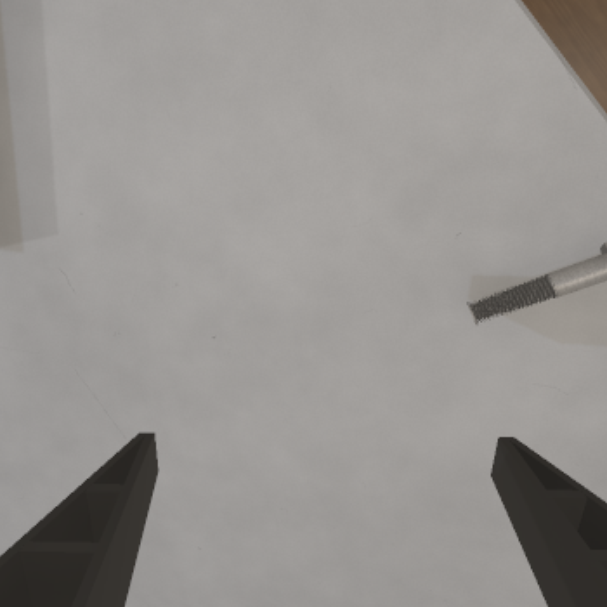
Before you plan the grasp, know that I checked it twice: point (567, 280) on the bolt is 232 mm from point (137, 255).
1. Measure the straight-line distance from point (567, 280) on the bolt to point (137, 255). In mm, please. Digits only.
232
